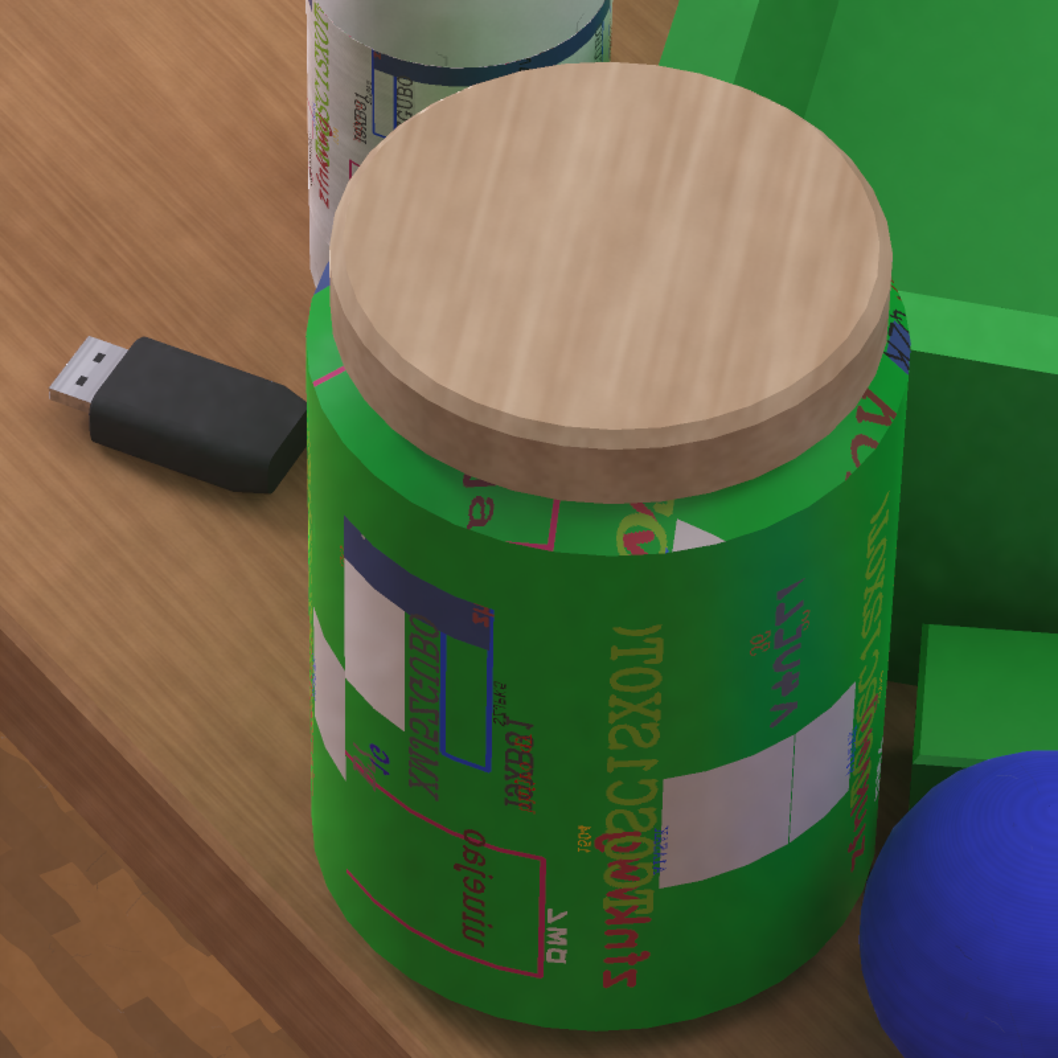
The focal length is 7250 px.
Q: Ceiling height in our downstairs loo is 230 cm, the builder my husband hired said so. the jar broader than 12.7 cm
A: Nope
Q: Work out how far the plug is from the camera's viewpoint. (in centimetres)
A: That's 120 cm.
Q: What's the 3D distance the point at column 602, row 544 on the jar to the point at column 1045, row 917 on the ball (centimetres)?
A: Roughly 9.2 cm.
